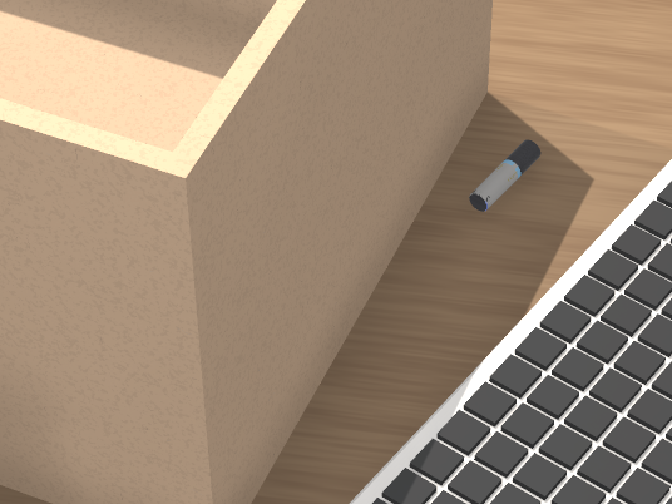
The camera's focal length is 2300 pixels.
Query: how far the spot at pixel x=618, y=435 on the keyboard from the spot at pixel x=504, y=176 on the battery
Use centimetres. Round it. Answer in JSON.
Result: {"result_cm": 16}
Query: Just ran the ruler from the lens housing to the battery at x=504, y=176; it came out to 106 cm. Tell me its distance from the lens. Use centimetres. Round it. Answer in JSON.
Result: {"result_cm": 106}
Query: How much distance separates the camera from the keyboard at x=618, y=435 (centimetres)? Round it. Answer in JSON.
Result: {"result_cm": 95}
